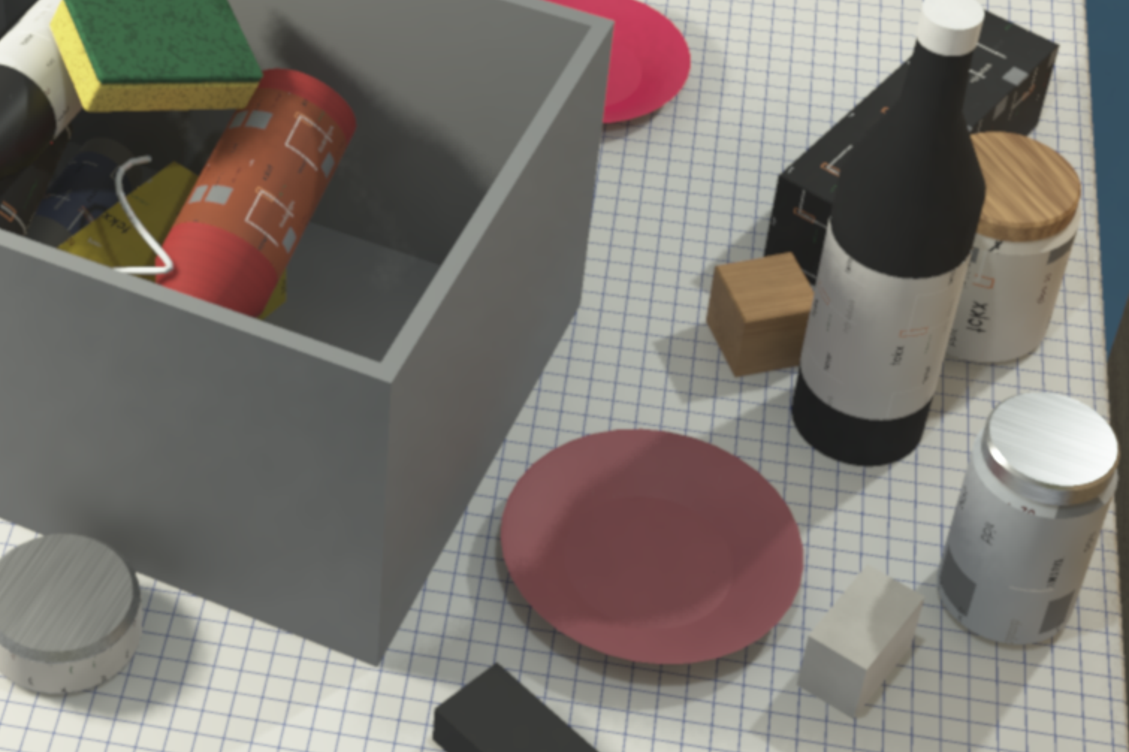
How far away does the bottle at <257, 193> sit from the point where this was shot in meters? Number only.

1.4

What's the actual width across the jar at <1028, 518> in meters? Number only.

0.07

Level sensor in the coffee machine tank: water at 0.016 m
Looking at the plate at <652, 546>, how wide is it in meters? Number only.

0.16

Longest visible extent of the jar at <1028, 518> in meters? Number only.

0.14

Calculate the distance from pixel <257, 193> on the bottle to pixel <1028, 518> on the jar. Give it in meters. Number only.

0.44

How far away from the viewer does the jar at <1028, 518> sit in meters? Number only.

1.27

